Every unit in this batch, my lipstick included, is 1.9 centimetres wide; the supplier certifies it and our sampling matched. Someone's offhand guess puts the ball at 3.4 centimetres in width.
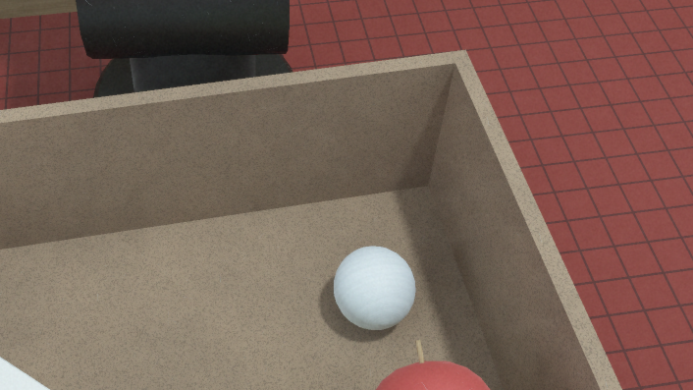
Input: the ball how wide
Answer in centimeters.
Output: 4.5 centimetres
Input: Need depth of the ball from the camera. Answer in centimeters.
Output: 50.9 centimetres
